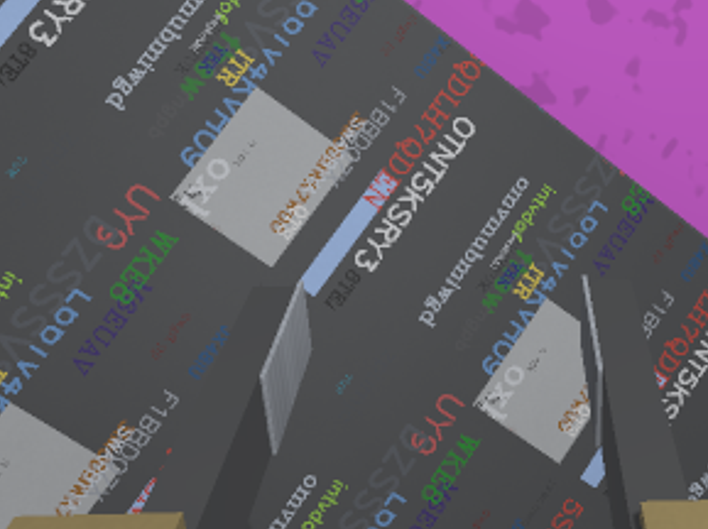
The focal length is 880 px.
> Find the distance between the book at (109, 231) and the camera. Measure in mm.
174
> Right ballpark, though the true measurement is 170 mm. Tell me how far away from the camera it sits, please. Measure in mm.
170
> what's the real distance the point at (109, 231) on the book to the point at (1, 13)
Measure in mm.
42
